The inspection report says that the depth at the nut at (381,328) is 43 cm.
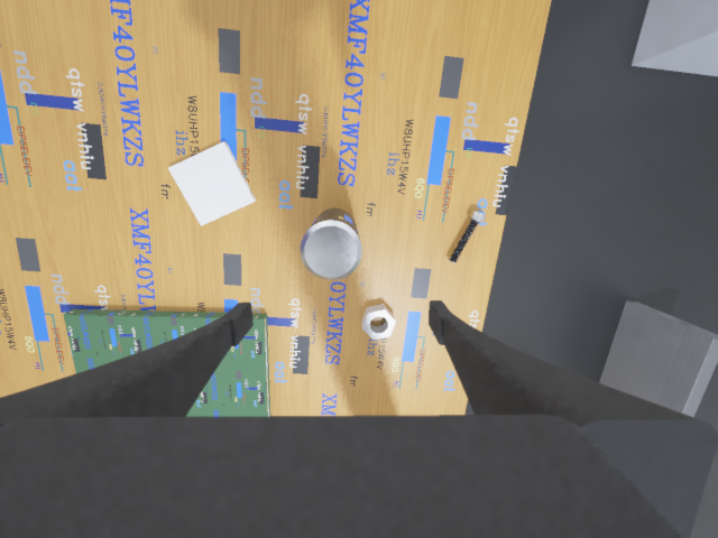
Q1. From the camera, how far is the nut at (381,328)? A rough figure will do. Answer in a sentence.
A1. It's 43 cm, as stated.

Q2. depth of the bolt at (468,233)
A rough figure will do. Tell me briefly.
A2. 40 cm.

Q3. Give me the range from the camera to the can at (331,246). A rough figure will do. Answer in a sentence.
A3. It's 27 cm away.

